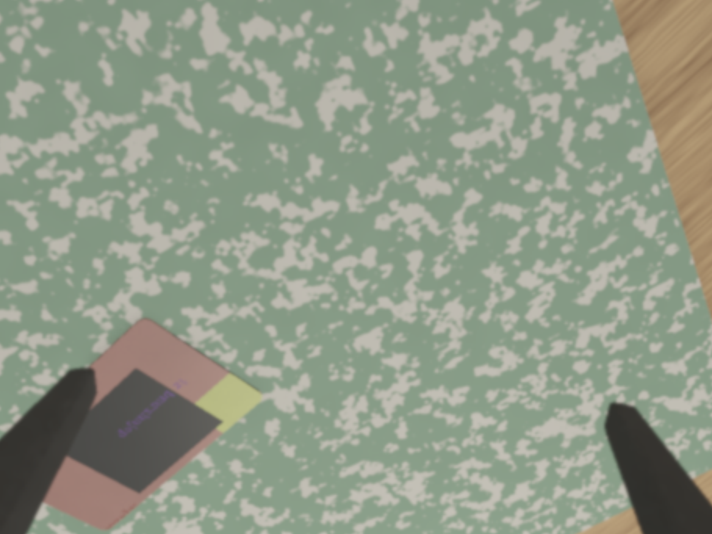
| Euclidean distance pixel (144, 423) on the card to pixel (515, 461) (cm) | 14.7 |
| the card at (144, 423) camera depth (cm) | 27.1 |
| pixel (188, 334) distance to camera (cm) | 25.5 |
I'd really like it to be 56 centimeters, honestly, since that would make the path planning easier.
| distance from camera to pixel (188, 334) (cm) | 25.5 |
